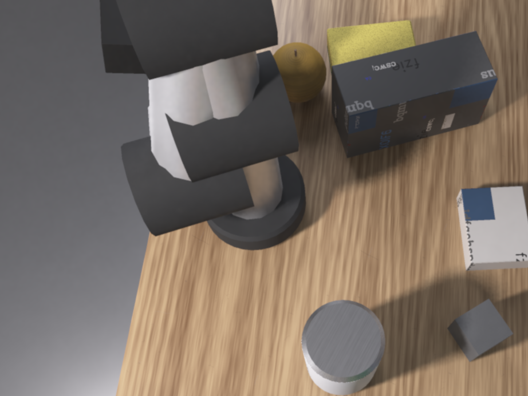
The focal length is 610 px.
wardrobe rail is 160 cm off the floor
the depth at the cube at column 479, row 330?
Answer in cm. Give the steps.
True span ≈ 5.3 cm
Endpoints: (457, 344), (500, 316)
Span in the image = √((500 − 457)² + (344 − 316)²) = 51 px
Distance from the camera = focal length × true span ÷ span in the image = 610 × 5.3 ÷ 51 = 63.4 cm
